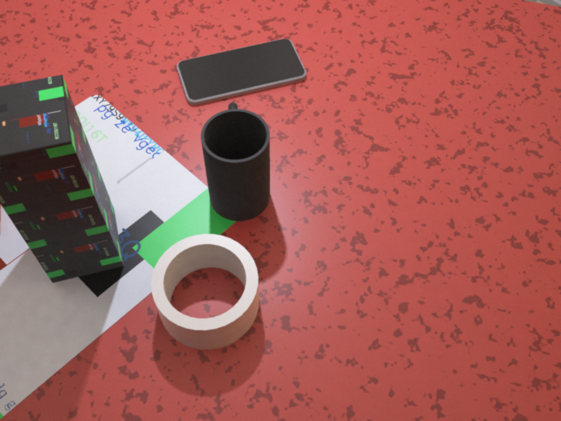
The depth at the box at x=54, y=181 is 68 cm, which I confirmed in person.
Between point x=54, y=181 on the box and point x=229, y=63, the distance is 47.1 cm.
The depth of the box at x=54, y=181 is 68 cm.
